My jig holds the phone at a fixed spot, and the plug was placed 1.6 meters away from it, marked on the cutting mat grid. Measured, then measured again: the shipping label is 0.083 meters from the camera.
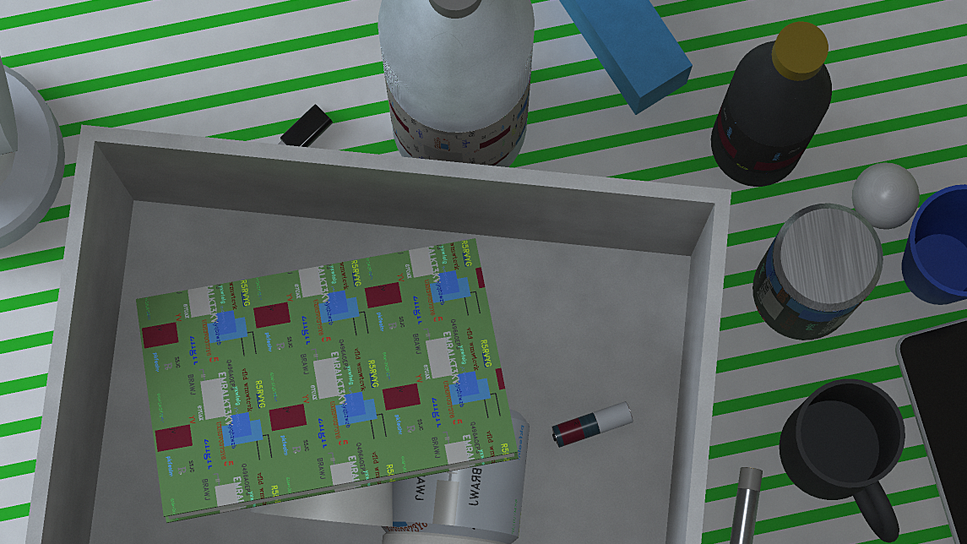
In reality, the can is 0.06 meters wide.
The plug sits 1.6 meters from the camera.
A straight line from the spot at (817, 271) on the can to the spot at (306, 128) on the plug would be 0.35 meters long.
